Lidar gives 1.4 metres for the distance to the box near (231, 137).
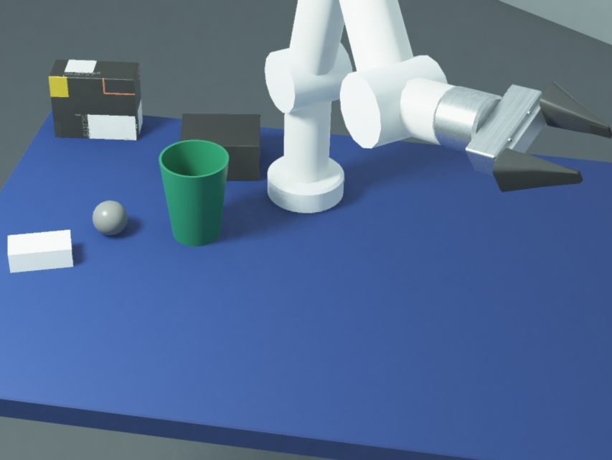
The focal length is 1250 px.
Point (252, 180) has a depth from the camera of 1.41 metres.
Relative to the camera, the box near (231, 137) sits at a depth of 1.4 metres.
